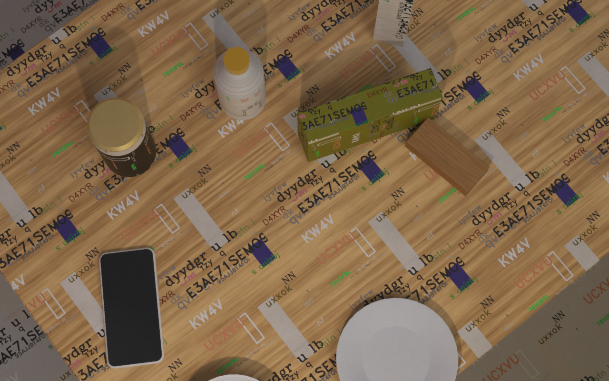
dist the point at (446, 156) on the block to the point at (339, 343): 0.27 m
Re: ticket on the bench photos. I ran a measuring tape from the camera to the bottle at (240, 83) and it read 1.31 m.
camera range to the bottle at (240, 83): 1.31 m
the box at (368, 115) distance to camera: 1.33 m
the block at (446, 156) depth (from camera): 1.38 m
